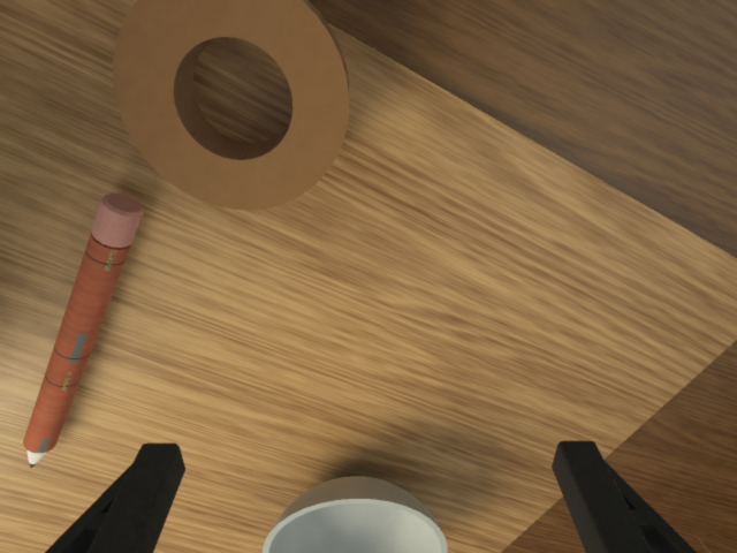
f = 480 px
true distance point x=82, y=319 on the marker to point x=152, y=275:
28 millimetres
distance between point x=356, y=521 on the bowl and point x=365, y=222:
168 millimetres
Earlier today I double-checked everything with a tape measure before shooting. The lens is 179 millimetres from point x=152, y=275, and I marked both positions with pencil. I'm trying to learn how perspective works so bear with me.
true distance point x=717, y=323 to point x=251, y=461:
216 millimetres
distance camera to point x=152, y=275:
179 millimetres
